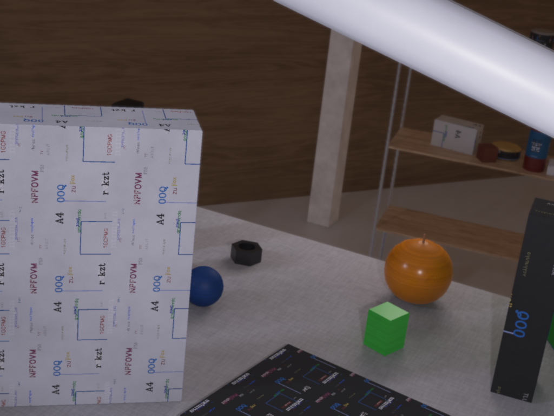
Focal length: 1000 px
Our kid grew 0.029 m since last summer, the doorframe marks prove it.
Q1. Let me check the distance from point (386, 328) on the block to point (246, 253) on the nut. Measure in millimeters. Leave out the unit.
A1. 226

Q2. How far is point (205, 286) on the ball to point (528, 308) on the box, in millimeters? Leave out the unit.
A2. 326

